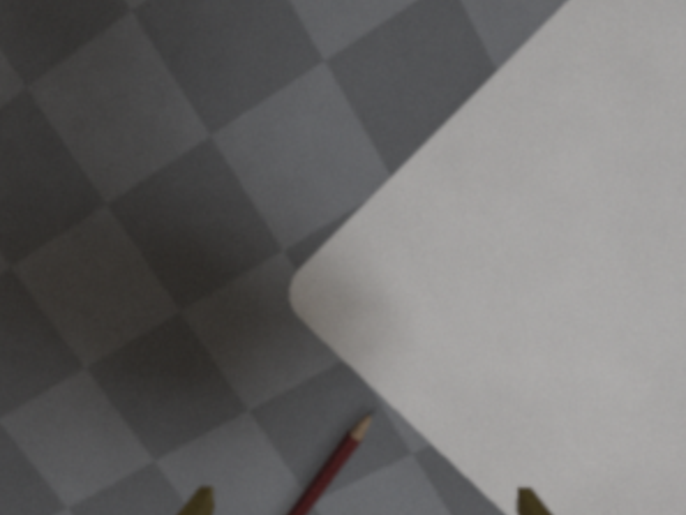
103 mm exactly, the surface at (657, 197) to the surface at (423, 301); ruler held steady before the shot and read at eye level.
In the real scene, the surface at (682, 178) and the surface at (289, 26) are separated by 167 mm, point to point.
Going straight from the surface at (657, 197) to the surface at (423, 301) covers 103 mm.
